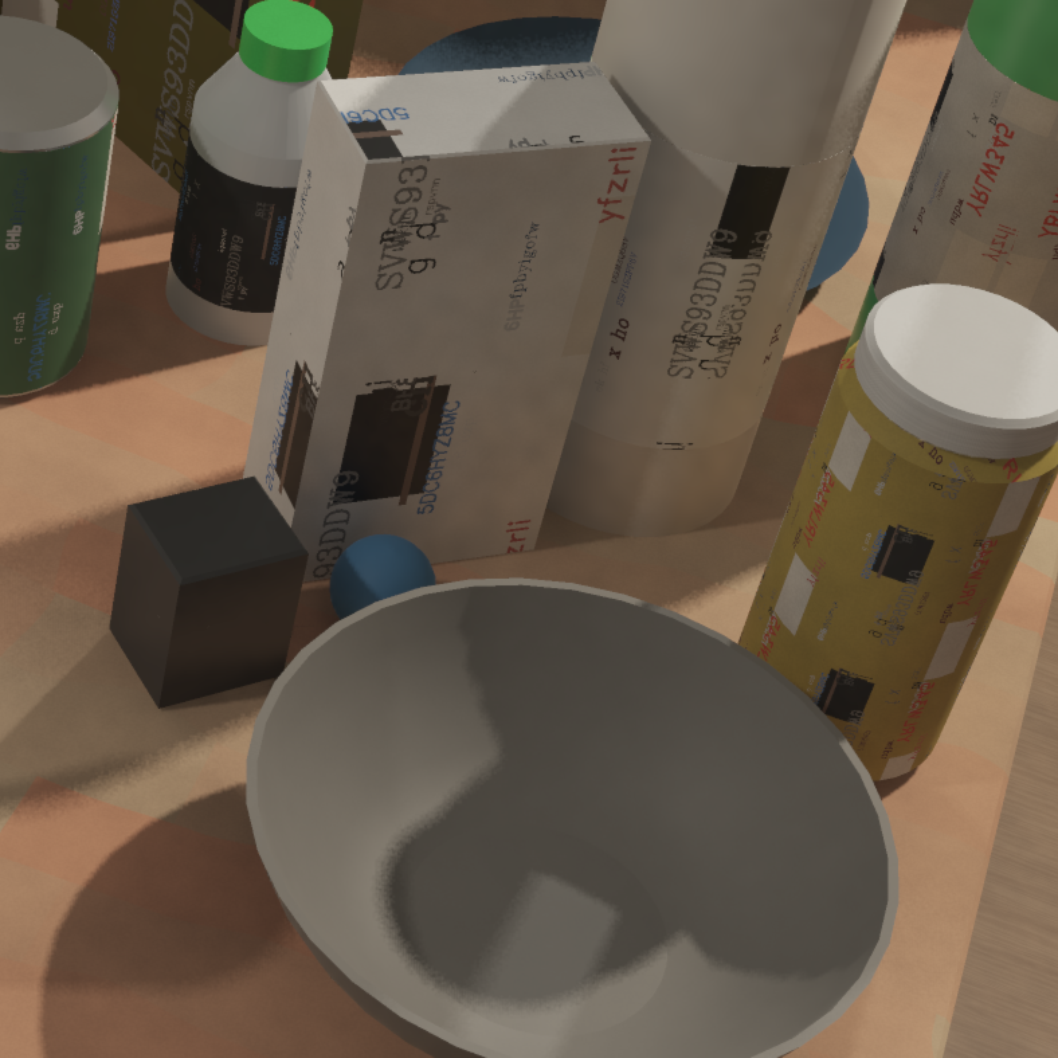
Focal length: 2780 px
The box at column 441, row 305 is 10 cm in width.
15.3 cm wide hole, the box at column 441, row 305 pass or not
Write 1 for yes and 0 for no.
1
